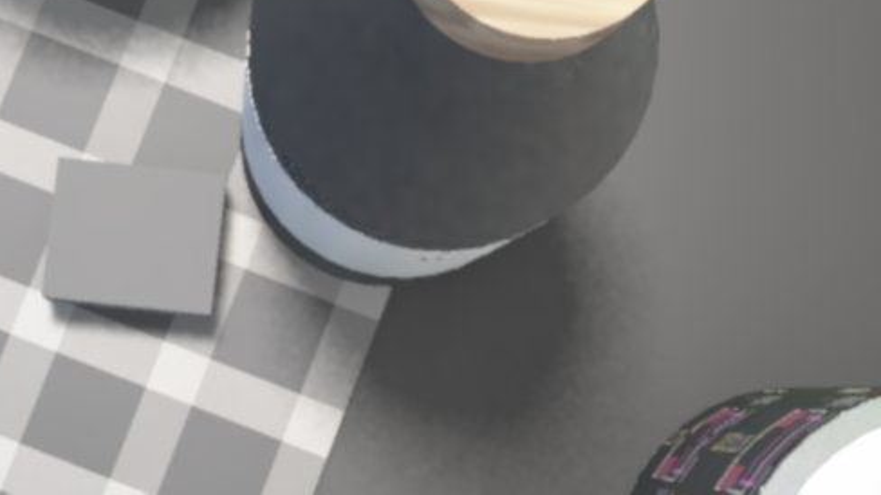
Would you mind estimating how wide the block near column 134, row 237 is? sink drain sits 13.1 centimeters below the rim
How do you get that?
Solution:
Depth: about 44.1 cm
Edges: (48, 228), (217, 246)
Size in the image = sqrt((217 - 48)^2 + (246 - 228)^2) = 170 px
Focal length: about 2260 px
Physical size = depth * size in the image / focal length = 44.1 * 170 / 2260 = 3.3 cm
